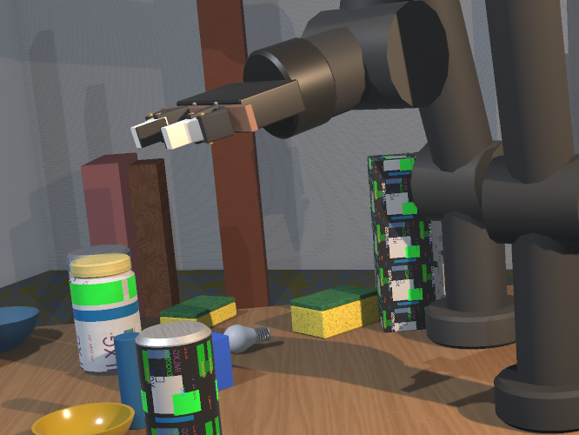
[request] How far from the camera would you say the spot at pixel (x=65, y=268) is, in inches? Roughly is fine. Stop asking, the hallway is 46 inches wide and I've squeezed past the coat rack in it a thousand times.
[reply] around 205 inches
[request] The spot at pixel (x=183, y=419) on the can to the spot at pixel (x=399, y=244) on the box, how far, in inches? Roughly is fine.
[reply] around 19 inches
